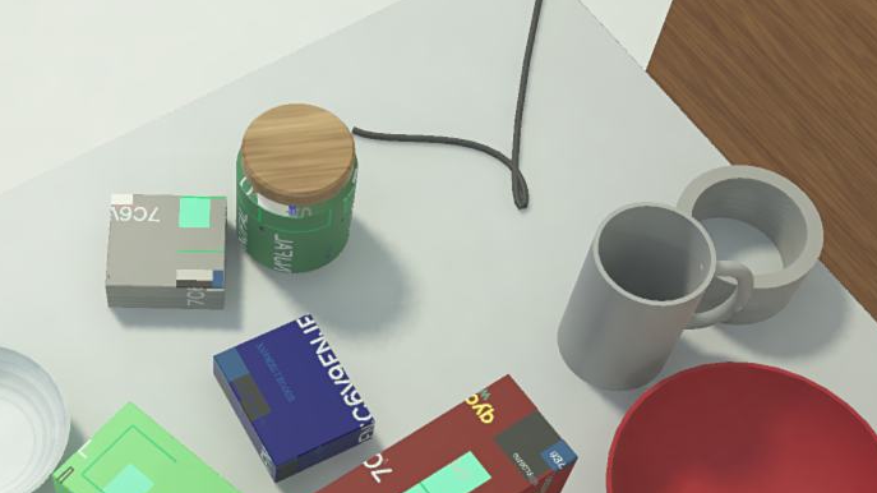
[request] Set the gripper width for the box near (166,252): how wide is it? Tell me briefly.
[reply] That'd be about 78 mm.
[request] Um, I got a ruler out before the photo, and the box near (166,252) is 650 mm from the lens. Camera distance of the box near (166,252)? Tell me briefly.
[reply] You said it's 650 mm.
